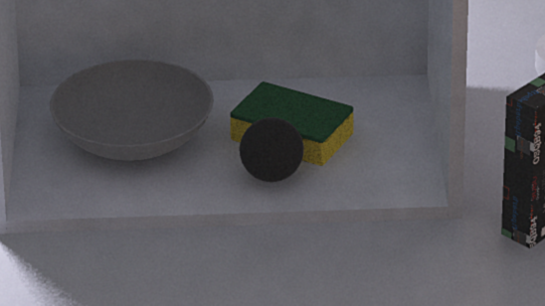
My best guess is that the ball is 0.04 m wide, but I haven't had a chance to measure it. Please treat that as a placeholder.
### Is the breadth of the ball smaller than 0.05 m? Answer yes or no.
no

